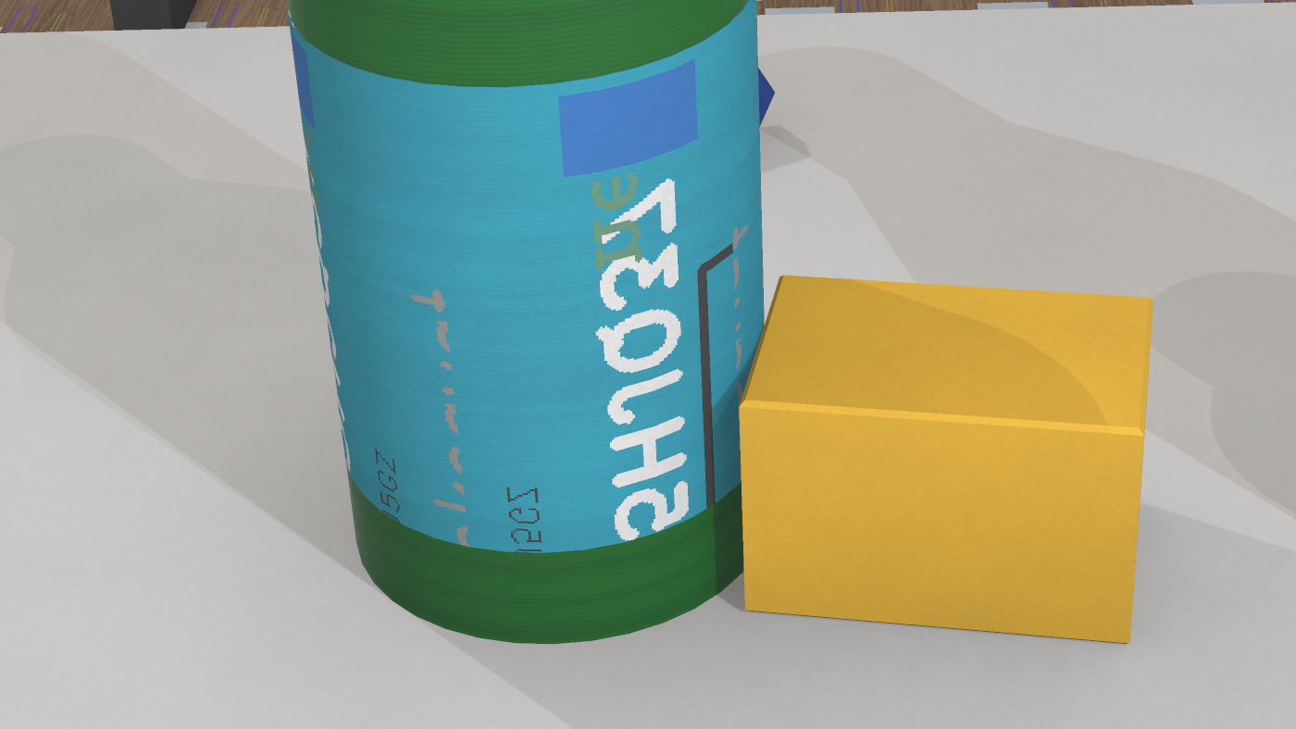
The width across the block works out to 5.1cm.
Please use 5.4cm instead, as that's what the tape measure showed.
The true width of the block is 5.4cm.
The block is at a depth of 35cm.
